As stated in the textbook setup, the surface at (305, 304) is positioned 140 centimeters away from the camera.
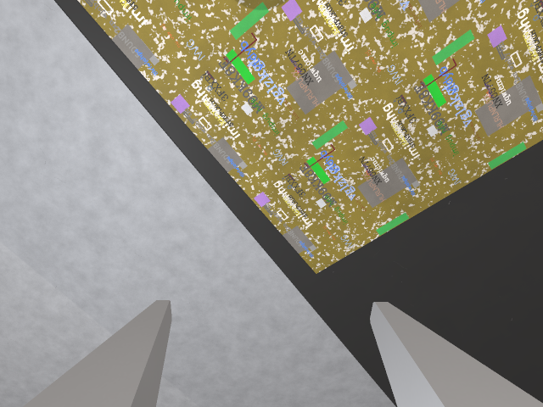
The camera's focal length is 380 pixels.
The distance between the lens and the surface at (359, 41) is 38.4 centimeters.
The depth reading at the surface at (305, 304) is 140 centimeters.
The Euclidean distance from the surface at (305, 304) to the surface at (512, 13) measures 116.4 centimeters.
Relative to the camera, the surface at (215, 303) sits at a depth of 137.3 centimeters.
